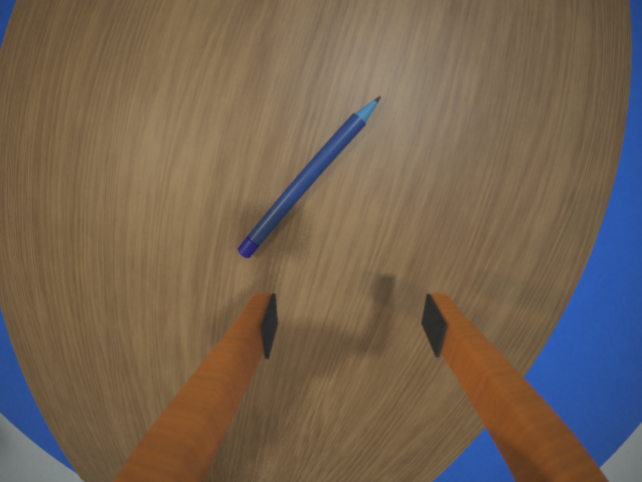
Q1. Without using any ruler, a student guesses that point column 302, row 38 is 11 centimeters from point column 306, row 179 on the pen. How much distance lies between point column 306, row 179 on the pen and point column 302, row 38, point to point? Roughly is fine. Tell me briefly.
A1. approx 9 centimeters

